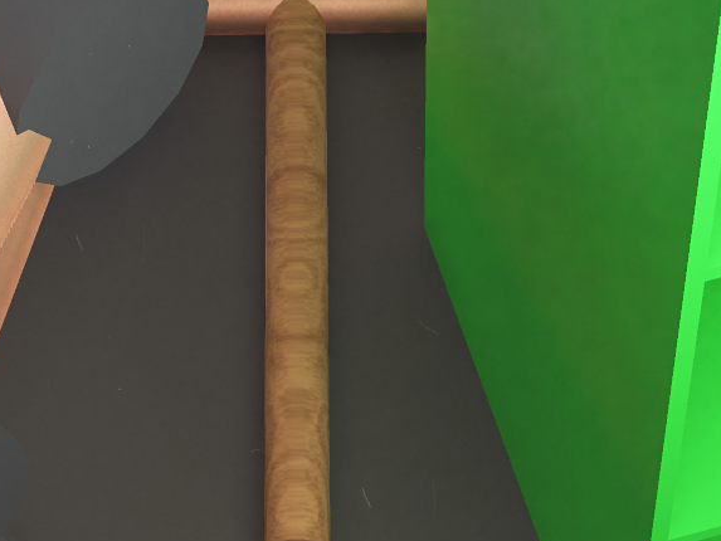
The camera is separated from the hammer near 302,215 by 129.7 centimetres.
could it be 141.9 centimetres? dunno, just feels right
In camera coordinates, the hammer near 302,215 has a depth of 129.7 centimetres.
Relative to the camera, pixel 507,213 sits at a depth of 115 centimetres.
